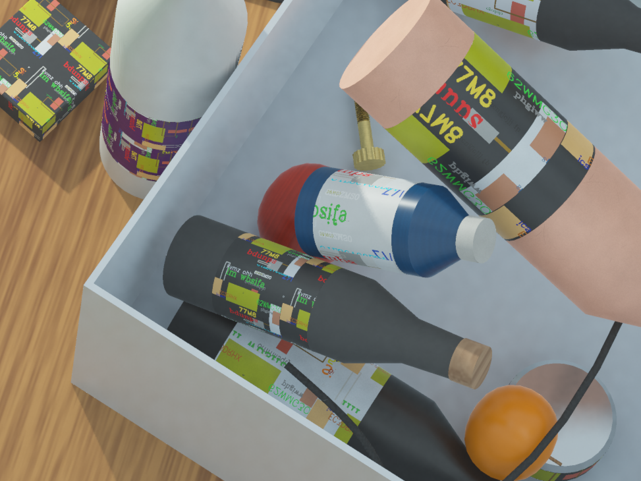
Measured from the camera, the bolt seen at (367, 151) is 1.89m away.
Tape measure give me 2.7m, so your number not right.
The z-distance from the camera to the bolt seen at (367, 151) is 2.7m.
